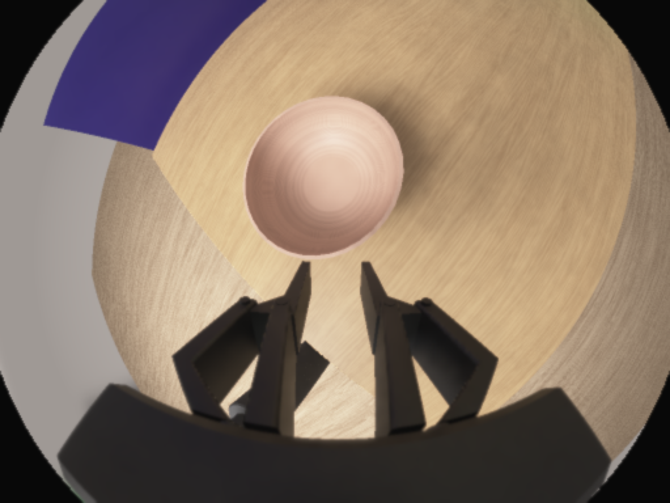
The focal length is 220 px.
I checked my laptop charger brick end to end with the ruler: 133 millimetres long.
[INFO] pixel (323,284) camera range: 226 millimetres.
